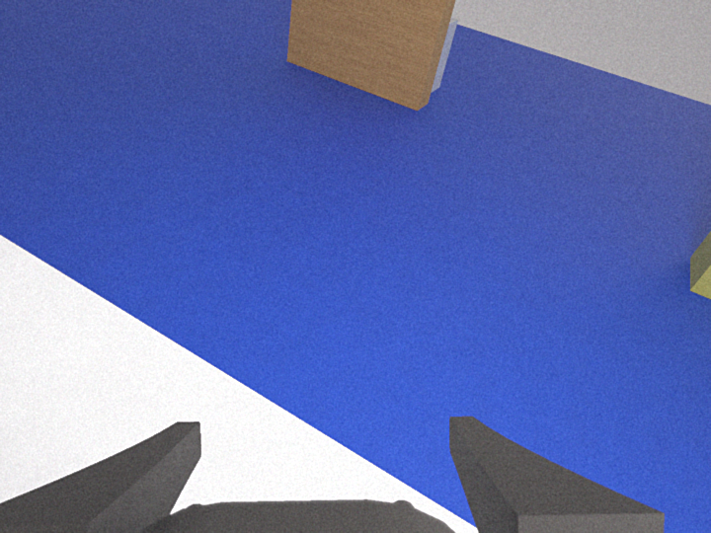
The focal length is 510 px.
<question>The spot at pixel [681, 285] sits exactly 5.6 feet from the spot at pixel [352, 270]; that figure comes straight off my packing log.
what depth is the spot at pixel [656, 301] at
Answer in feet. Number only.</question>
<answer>8</answer>
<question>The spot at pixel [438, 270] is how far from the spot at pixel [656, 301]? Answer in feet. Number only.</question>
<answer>3.5</answer>
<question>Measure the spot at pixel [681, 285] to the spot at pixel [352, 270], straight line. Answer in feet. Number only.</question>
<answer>5.6</answer>
